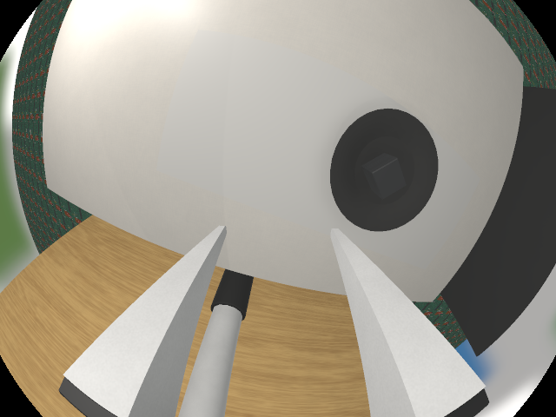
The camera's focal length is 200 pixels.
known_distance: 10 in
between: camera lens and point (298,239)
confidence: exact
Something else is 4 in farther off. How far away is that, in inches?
It works out to 14 in.
